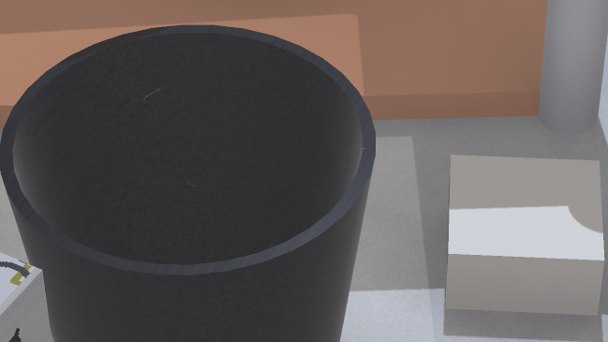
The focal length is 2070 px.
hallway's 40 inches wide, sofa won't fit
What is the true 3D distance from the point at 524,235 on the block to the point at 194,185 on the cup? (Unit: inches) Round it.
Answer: 4 inches
